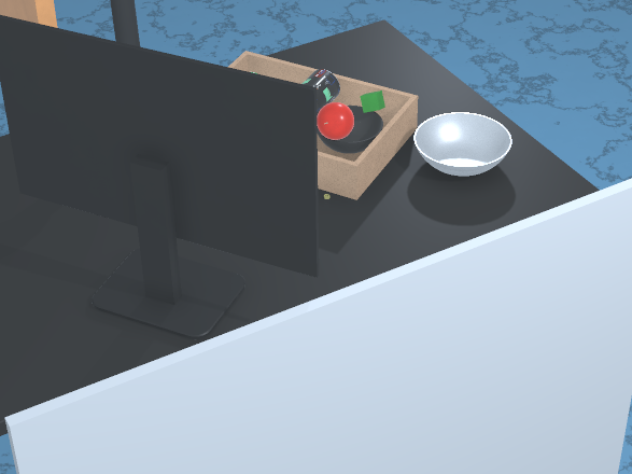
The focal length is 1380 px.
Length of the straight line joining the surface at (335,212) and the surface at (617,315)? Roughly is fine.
2 feet

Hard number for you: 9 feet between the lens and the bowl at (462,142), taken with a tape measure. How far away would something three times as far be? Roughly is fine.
27 feet

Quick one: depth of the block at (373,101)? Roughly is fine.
9 feet

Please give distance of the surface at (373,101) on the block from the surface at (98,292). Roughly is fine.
2 feet

